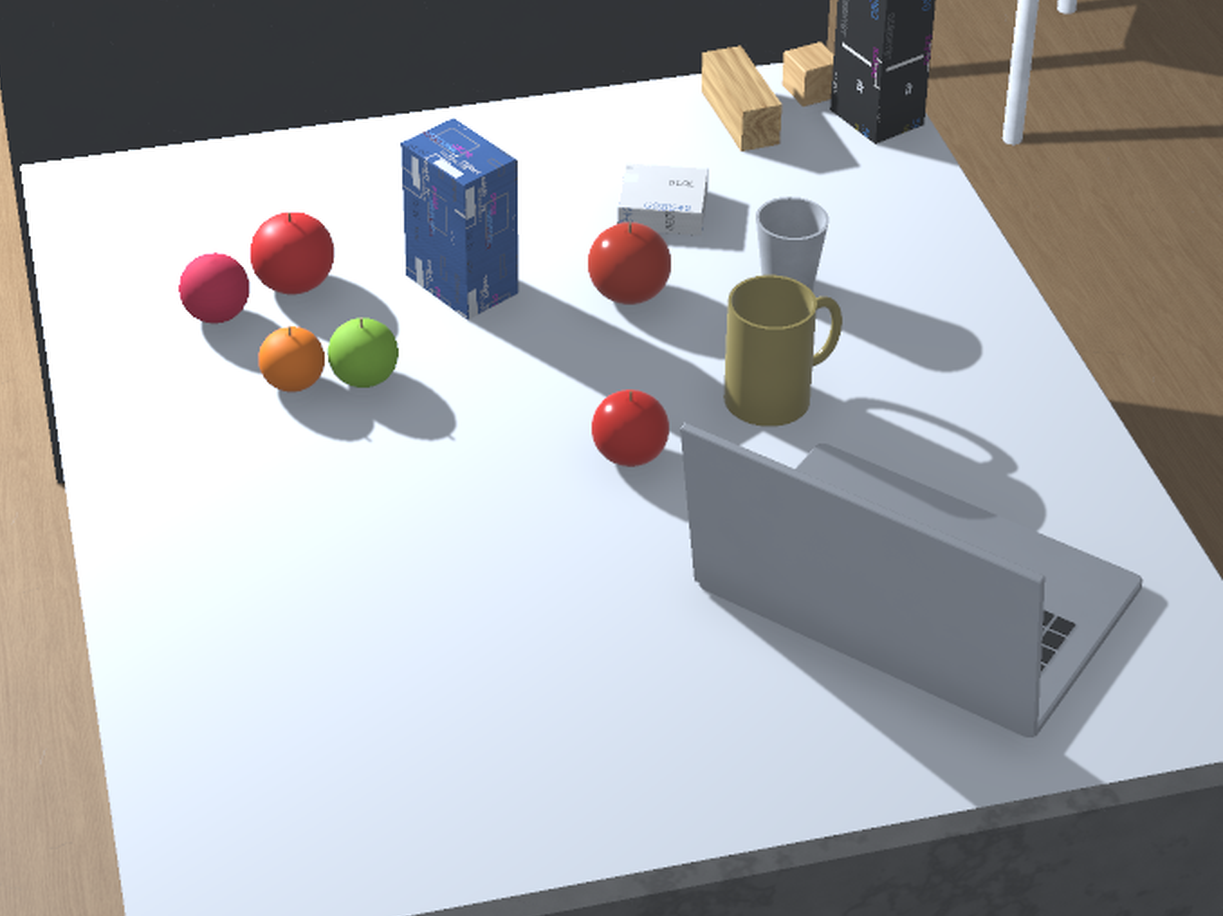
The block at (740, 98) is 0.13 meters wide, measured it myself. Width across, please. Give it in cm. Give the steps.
Physical span = 13.0 cm (as stated)
No estimate is needed, so the answer is 13.0 cm.
